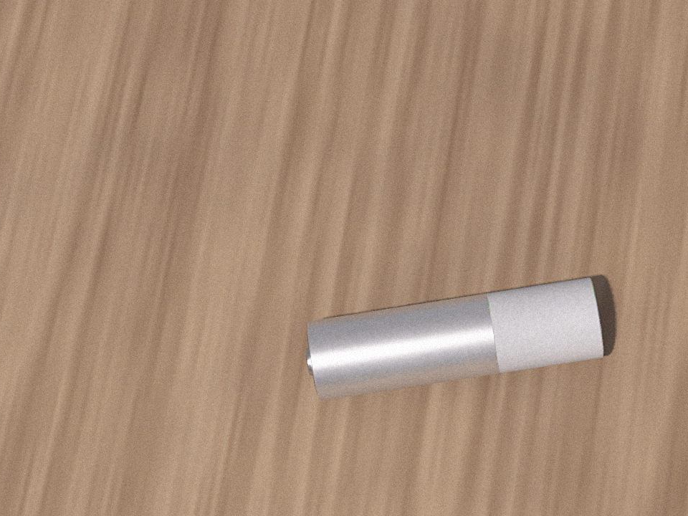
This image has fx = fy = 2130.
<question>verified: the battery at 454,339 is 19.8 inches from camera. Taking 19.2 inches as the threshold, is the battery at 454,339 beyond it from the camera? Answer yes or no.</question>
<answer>Yes.</answer>
